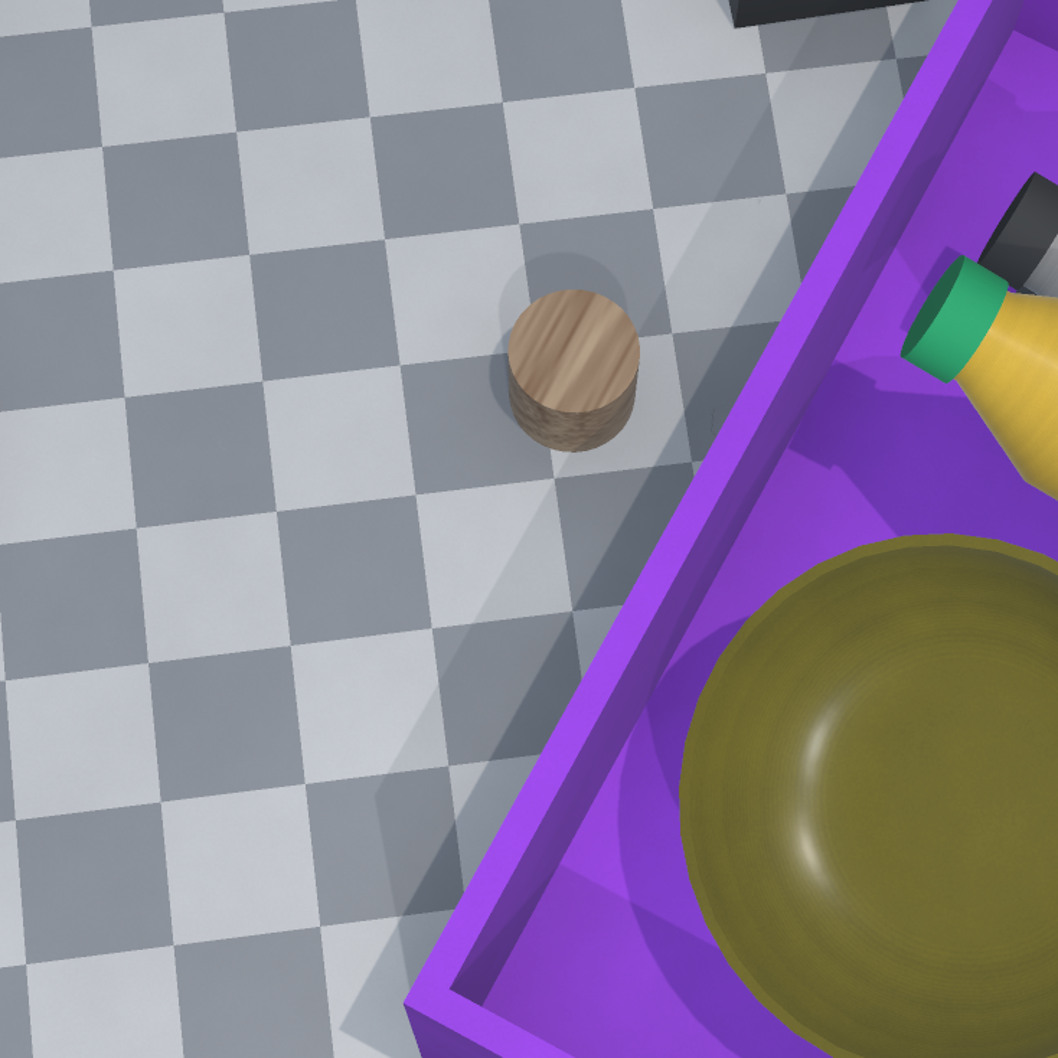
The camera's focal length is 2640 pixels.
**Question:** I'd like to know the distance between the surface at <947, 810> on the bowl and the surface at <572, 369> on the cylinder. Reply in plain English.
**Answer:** The surface at <947, 810> on the bowl and the surface at <572, 369> on the cylinder are 179 millimetres apart.

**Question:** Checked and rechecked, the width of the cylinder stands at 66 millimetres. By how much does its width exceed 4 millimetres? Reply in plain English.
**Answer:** It works out to 62 millimetres.

